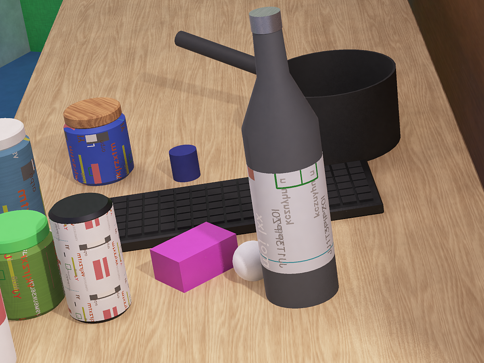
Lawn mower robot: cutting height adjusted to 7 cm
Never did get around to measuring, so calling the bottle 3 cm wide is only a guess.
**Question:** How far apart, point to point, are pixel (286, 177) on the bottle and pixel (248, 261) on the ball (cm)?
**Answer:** Looks like 14 cm.

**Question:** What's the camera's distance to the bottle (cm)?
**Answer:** Somewhere near 130 cm.

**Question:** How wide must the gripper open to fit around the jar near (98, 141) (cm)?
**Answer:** Around 8 cm across.

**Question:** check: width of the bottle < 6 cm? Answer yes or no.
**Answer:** No.

